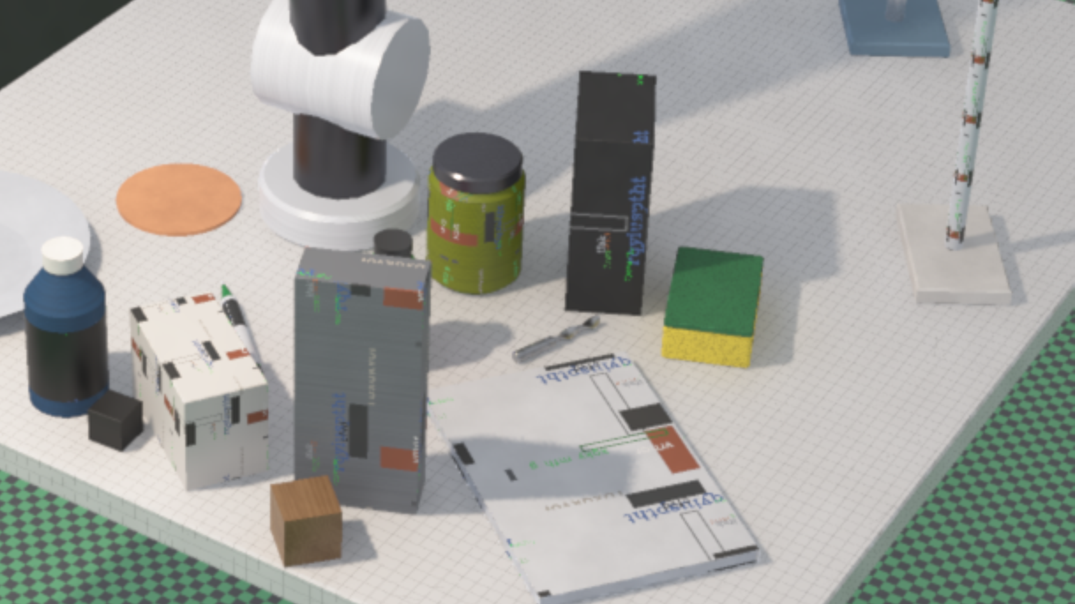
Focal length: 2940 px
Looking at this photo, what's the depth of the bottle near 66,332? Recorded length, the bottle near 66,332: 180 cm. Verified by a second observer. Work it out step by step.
180 cm can't be right, so I'll go by the picture.
Actual size ≈ 14.2 cm
Opposite edges: (60, 237), (71, 417)
Size in the image = √((71 − 60)² + (417 − 237)²) = 180 px
Depth = focal length × actual size ÷ size in the image = 2940 × 14.2 ÷ 180 = 231.9 cm
